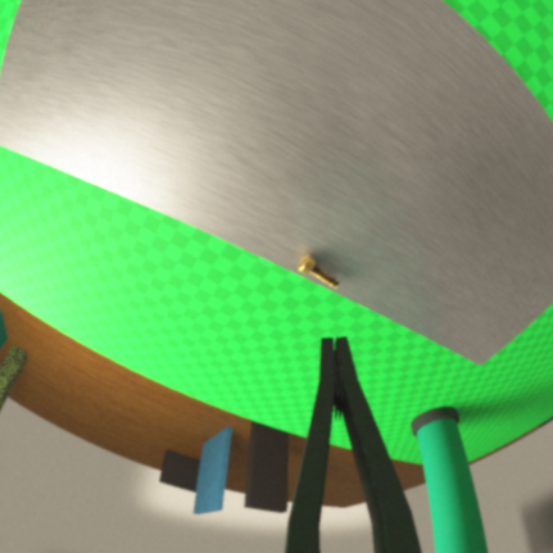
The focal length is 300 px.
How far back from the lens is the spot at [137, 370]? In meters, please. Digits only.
0.386
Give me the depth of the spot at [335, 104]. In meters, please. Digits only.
0.185
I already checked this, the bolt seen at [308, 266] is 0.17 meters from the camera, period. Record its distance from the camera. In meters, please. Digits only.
0.17
